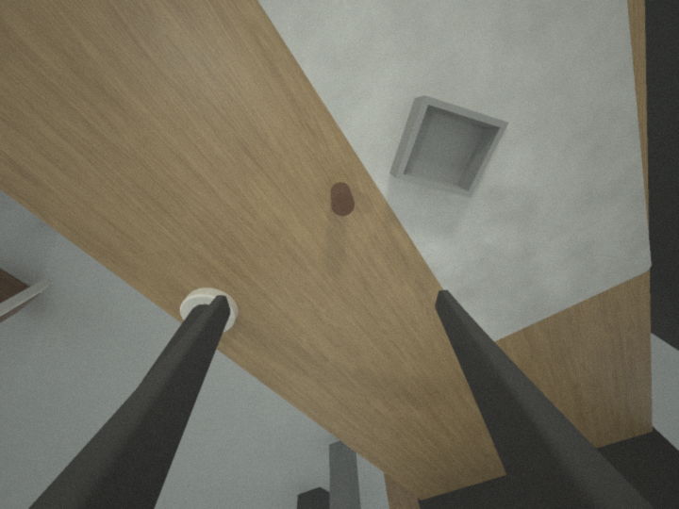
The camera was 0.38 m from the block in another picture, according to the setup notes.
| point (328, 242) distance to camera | 0.386 m. |
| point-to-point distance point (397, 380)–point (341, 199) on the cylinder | 0.463 m. |
